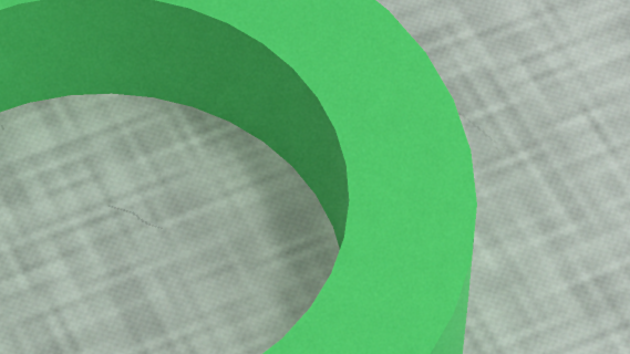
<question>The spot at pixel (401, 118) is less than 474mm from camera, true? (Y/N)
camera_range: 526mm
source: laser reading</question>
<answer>N</answer>
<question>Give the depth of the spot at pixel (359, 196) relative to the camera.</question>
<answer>516mm</answer>
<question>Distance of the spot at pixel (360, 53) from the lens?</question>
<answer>535mm</answer>
